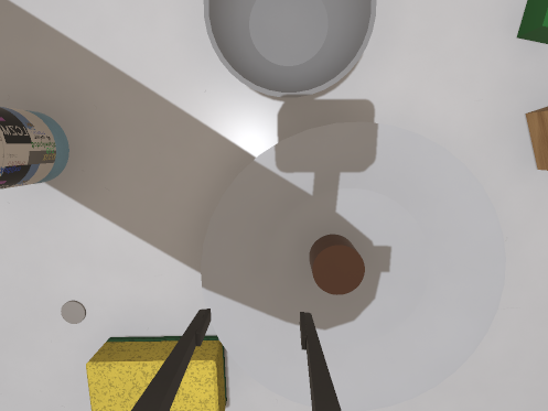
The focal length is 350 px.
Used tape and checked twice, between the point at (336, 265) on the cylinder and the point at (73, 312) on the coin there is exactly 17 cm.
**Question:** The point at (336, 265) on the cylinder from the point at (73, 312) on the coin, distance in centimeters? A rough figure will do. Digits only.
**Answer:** 17

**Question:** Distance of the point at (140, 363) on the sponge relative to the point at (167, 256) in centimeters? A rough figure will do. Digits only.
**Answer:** 6

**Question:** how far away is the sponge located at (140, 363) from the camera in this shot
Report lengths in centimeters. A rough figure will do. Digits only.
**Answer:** 20

